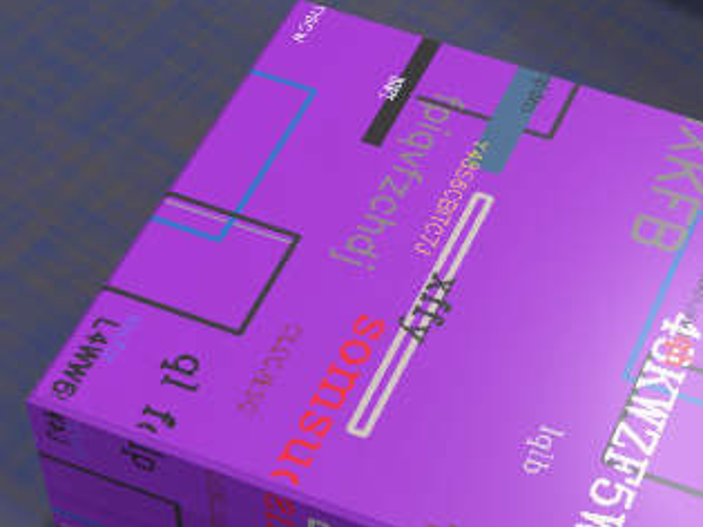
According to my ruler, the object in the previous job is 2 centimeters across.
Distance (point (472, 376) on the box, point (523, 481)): 1.6 centimeters
